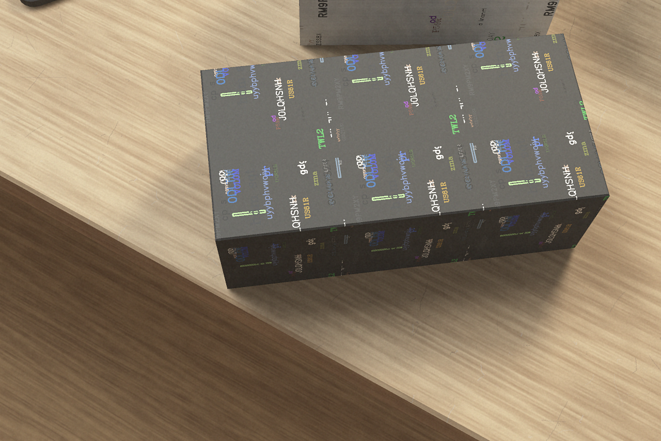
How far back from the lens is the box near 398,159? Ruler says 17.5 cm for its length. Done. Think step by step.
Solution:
True span ≈ 17.5 cm (your figure)
Opposite edges: (210, 180), (591, 135)
Apparent span = √((591 - 210)² + (180 - 135)²) = 384 px
Focal length ≈ 910 px
Depth = focal length · true span / apparent span = 910 · 17.5 / 384 = 41.5 cm
